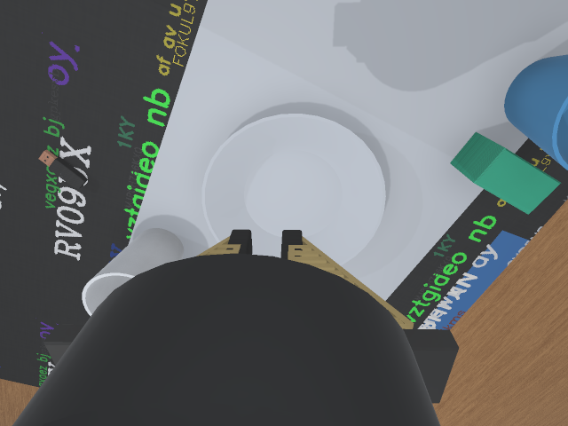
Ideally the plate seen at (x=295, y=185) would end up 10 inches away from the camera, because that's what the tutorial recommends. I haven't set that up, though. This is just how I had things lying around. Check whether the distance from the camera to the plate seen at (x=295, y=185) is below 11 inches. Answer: no
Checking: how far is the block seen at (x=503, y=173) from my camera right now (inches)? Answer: 11 inches
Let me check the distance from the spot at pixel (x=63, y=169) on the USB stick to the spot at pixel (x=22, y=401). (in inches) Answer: 73 inches
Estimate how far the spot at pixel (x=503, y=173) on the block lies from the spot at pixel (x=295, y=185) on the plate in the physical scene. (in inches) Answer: 7 inches
